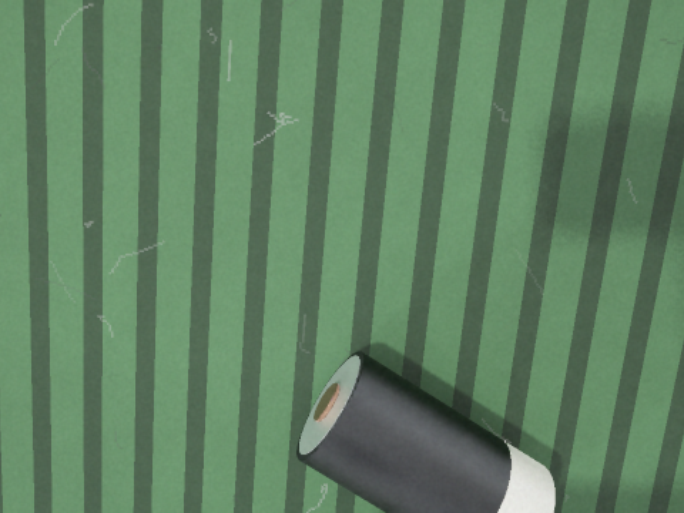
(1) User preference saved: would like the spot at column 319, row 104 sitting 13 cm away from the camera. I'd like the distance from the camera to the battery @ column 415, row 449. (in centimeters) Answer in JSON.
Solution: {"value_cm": 15.3}
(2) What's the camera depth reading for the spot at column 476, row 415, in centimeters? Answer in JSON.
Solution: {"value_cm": 18.6}
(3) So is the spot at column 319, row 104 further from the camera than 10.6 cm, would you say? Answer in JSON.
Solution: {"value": true}
